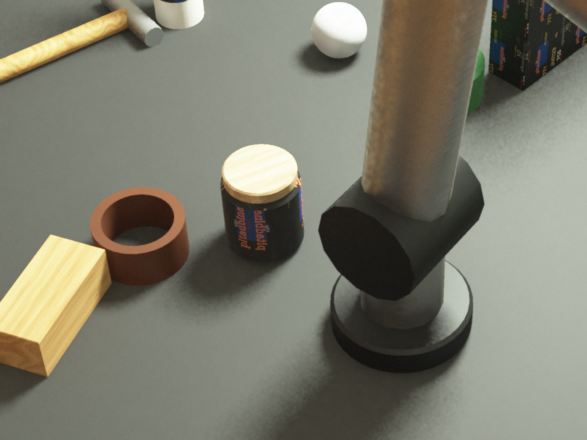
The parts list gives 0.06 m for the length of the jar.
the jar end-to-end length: 0.06 m
